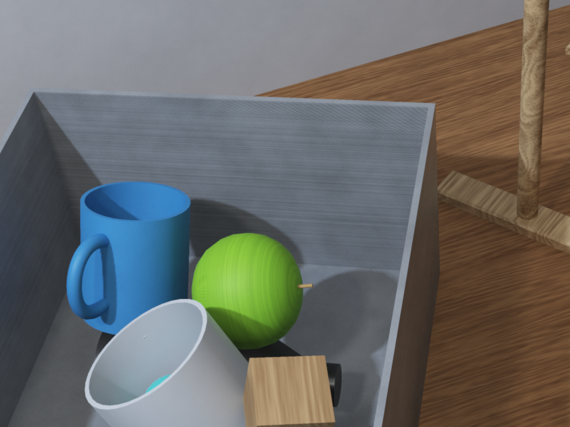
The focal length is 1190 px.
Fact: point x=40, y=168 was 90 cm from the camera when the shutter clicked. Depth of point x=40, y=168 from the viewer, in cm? The stated value is 90 cm.
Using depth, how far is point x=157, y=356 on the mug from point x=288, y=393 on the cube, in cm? It comes to 13.3 cm.
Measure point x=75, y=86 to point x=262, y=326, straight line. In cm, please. It comes to 37.8 cm.
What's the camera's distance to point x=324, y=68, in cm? 113.2 cm from the camera.
